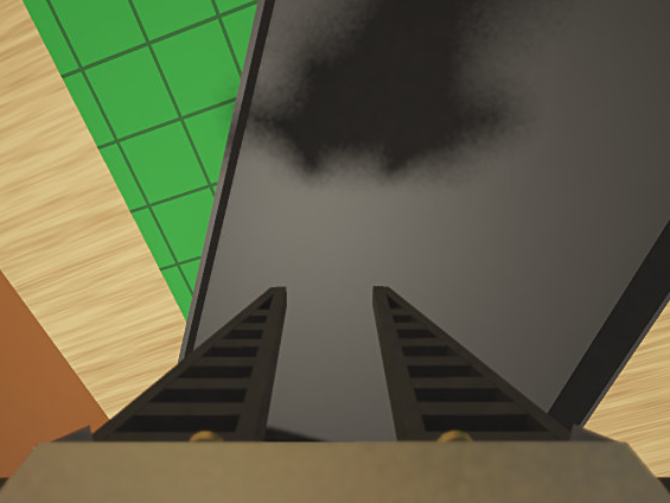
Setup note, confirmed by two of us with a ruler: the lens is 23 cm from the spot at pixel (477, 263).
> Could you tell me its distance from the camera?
23 cm
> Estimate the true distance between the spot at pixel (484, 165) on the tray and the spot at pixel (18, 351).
about 155 cm
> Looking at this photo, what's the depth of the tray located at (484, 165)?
about 21 cm
